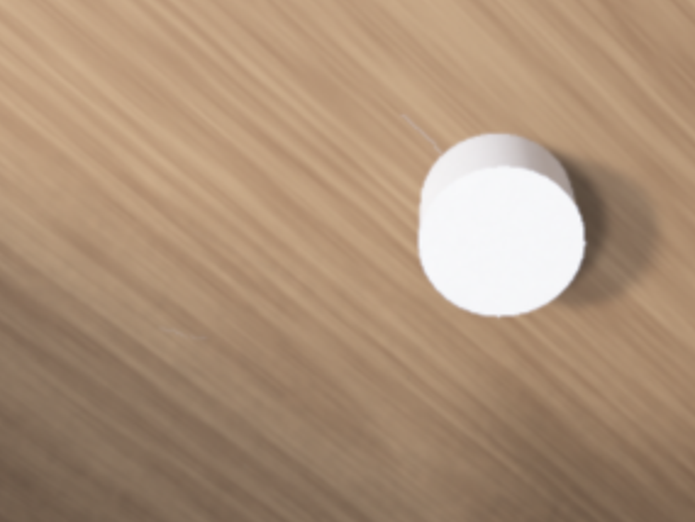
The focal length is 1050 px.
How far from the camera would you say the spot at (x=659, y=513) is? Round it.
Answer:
0.3 m
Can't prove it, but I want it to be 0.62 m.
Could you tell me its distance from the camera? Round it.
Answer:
0.3 m
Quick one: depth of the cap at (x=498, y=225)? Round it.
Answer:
0.24 m
